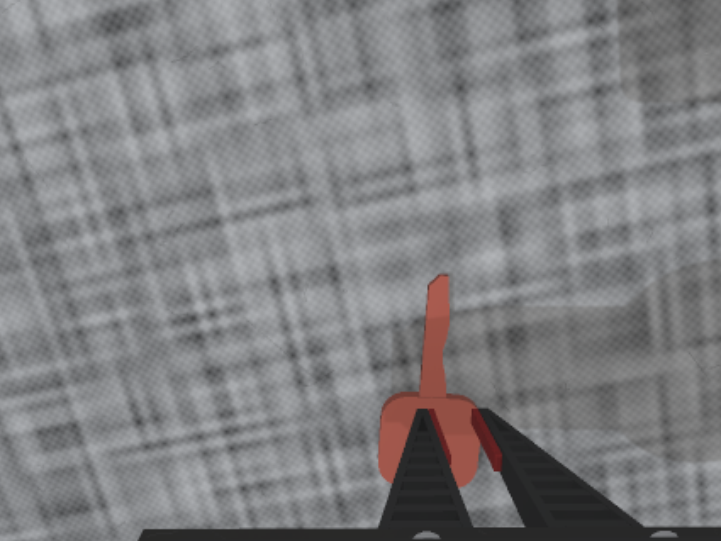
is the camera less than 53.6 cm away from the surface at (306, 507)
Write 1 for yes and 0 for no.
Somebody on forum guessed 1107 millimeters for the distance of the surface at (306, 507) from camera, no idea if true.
1

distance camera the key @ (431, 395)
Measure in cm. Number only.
15.4

